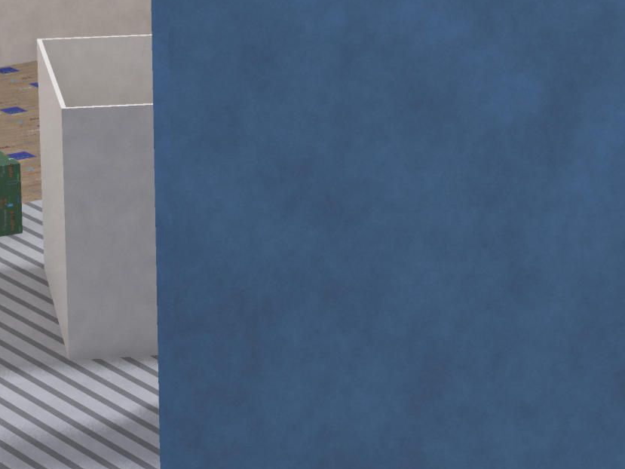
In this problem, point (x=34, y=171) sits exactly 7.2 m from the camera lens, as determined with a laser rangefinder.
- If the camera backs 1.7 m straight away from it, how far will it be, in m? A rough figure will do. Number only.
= 8.9
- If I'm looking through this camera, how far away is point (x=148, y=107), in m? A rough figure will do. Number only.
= 2.9
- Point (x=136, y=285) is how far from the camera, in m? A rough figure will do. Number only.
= 2.9
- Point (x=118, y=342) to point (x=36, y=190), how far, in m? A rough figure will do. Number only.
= 4.1
